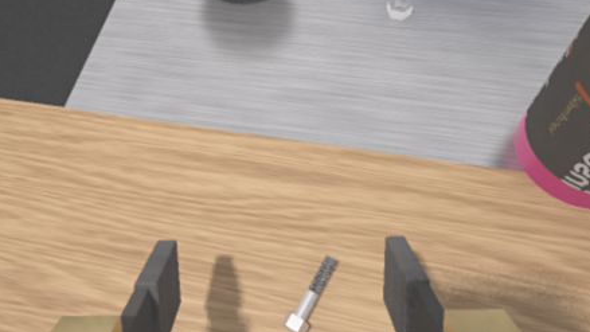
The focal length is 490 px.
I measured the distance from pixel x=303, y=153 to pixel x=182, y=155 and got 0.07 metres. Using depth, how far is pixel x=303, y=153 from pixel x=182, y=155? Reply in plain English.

Straight line: 0.07 metres.

